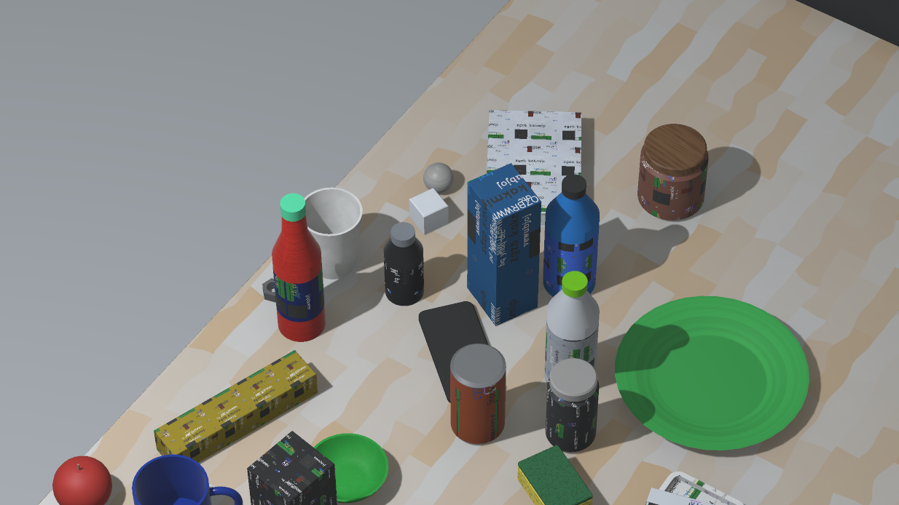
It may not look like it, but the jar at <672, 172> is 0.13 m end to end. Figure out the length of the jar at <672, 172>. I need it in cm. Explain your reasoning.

Physical size = 13.0 cm (your figure)
There's nothing to calculate: the length is 13.0 cm.
